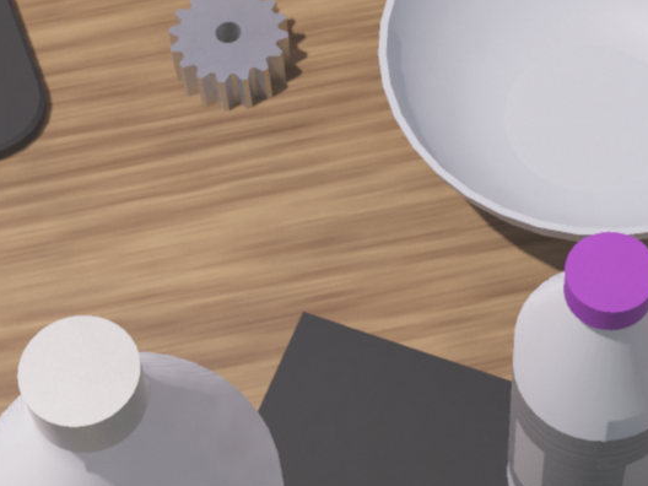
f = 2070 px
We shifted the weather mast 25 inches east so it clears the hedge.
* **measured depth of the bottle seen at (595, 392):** 27.5 inches
